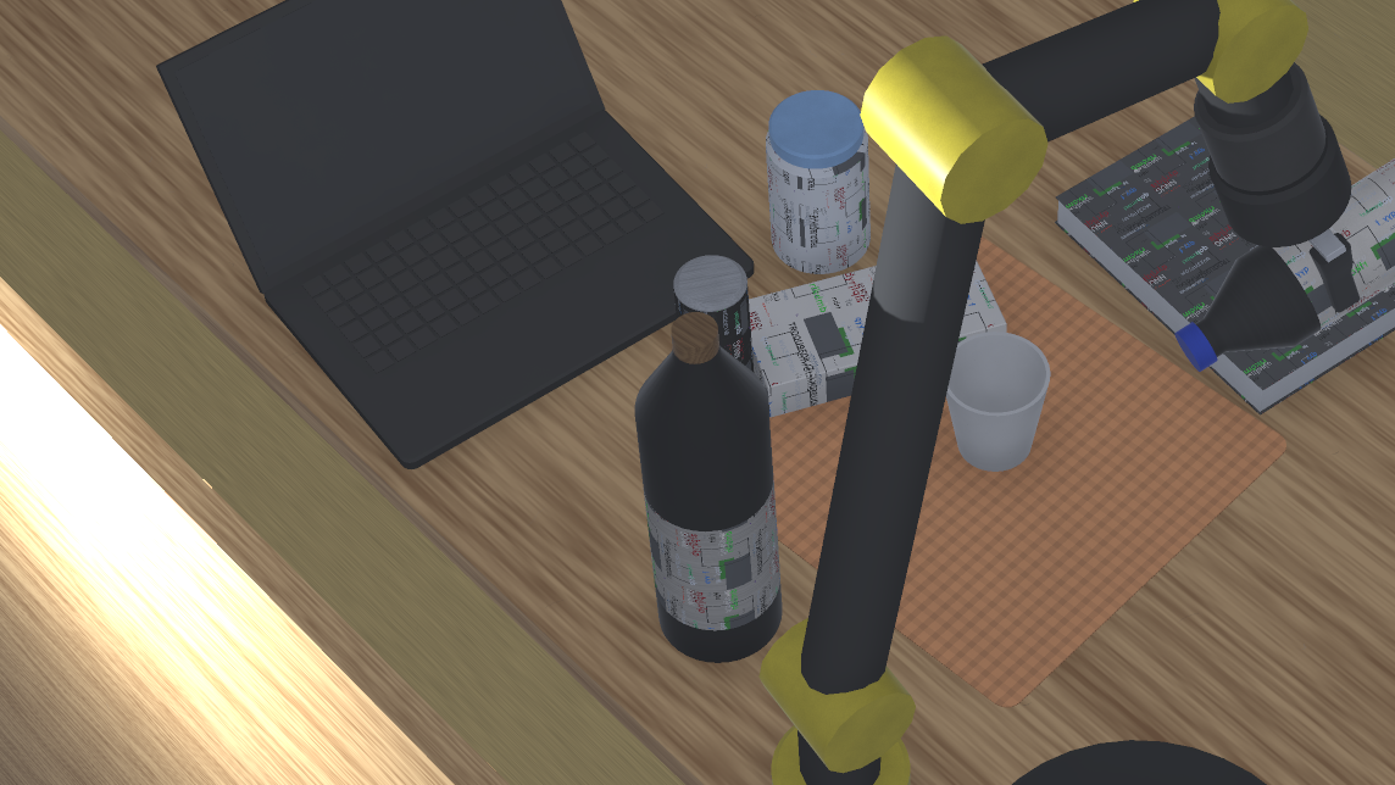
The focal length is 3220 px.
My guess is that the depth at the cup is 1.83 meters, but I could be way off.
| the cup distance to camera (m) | 2.37 |
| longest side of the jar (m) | 0.15 |
